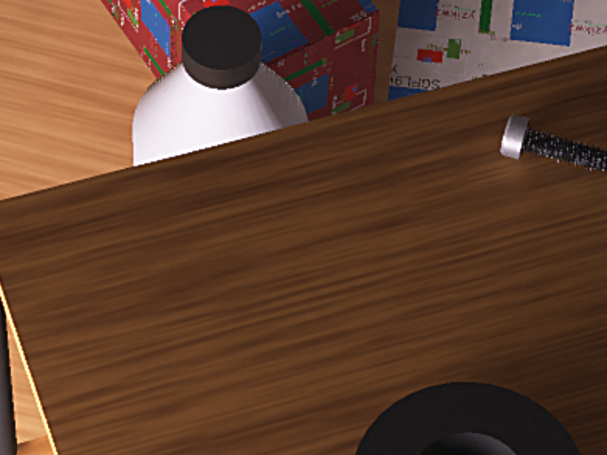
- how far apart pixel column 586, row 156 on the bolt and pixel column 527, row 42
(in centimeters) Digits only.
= 56.8
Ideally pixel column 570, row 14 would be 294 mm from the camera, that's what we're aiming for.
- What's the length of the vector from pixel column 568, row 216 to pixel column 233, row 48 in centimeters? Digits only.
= 33.6
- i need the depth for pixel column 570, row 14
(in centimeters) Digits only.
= 163
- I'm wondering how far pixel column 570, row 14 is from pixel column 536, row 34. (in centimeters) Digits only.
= 1.9
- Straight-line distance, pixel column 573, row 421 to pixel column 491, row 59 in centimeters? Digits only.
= 61
